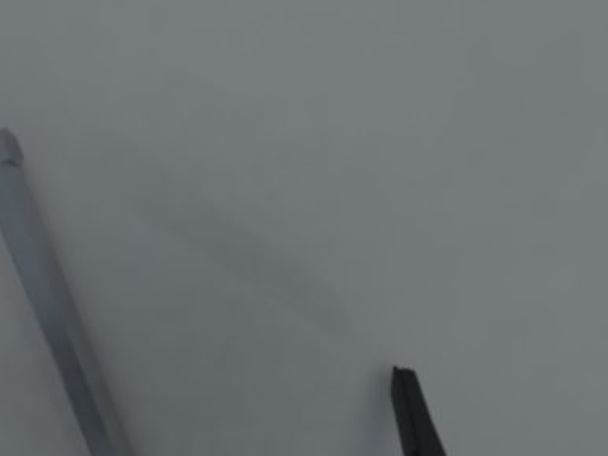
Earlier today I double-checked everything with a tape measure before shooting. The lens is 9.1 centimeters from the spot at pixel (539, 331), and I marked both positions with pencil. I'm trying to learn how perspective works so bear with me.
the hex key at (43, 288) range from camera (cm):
8
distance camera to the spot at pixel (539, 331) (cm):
9.1
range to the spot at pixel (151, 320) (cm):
8.7
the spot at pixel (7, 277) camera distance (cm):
8.4
